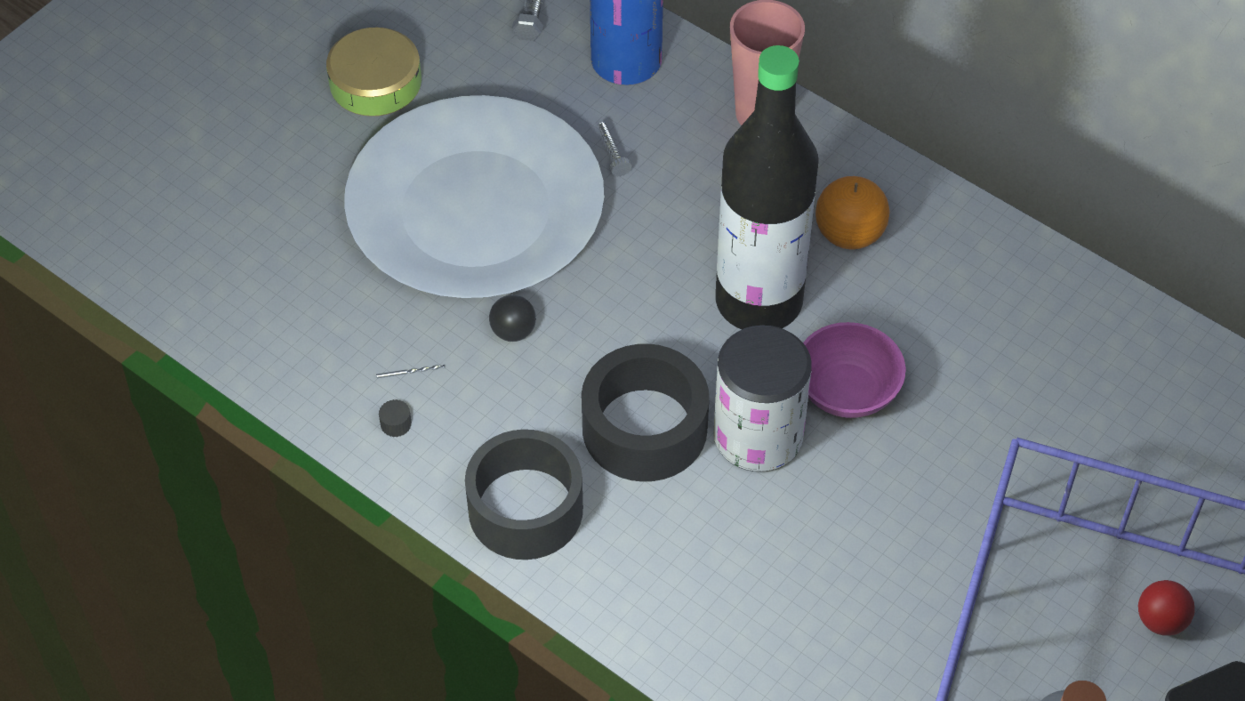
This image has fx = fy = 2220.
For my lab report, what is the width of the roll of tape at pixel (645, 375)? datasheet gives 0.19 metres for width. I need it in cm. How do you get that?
Physical span ≈ 19.0 cm (your figure)
No estimate is needed, so the answer is 19.0 cm.
